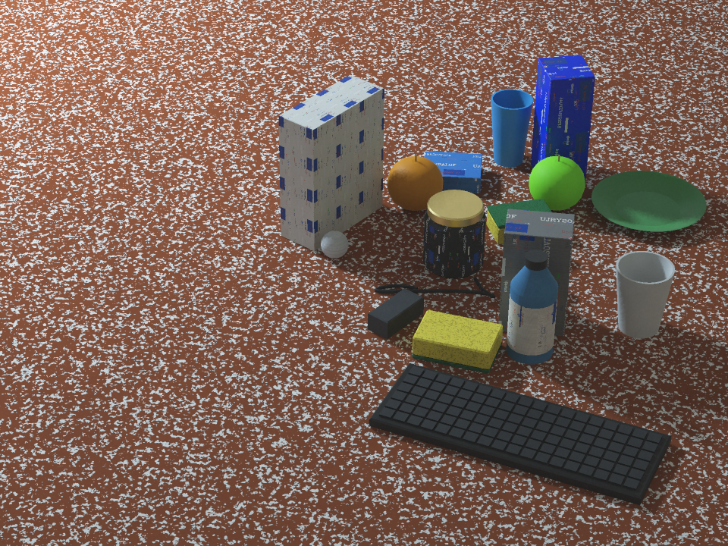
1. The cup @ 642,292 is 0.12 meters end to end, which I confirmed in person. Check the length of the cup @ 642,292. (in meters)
0.12 meters
